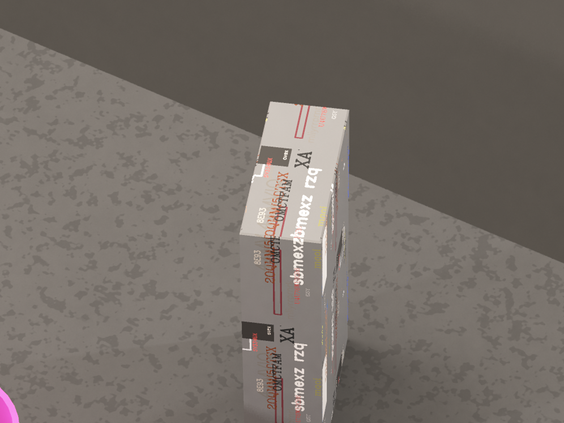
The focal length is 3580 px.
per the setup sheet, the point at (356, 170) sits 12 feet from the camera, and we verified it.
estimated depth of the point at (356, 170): 12 feet.
